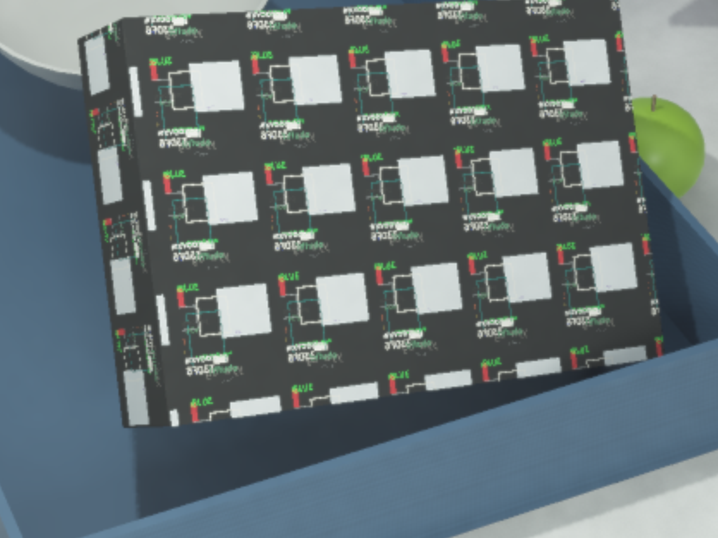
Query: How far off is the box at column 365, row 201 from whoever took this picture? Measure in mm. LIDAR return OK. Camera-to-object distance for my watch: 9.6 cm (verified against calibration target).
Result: 1050
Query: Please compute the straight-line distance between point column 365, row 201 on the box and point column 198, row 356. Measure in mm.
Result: 117
